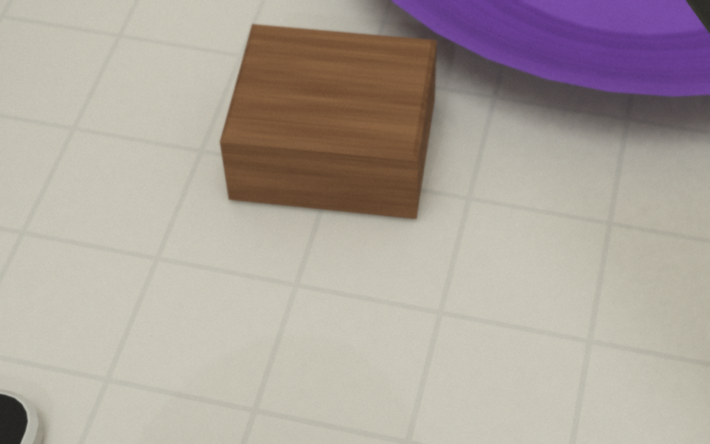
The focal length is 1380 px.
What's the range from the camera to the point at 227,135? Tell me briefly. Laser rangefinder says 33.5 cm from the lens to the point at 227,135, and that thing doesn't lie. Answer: 33.5 cm, going by the figure you gave.
